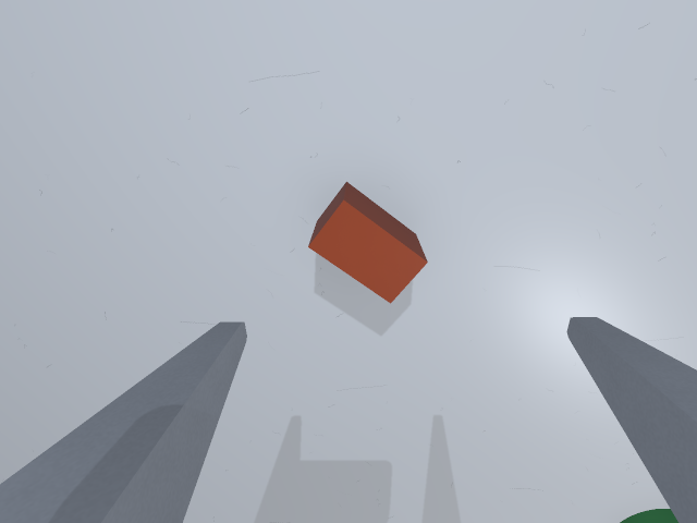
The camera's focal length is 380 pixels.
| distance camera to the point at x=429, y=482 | 35.6 centimeters. |
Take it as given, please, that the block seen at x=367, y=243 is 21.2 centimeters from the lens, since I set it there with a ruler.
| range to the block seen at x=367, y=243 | 21.2 centimeters. |
